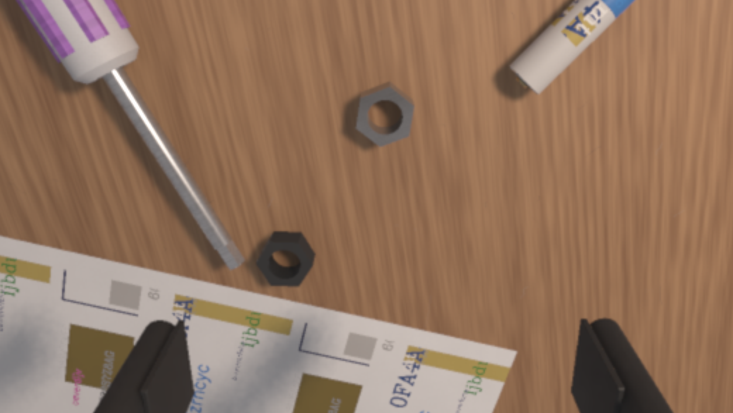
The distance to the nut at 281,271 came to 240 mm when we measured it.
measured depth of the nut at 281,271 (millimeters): 240
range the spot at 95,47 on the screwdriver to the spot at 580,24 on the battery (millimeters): 152
